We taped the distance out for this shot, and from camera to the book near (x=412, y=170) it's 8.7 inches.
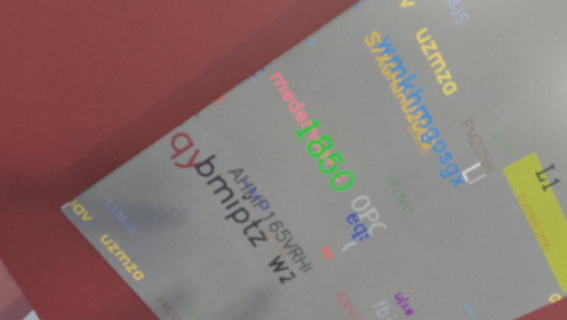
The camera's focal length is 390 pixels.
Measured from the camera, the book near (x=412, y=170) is 8.7 inches away.
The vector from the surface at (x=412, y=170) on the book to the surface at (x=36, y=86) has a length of 9.2 inches.
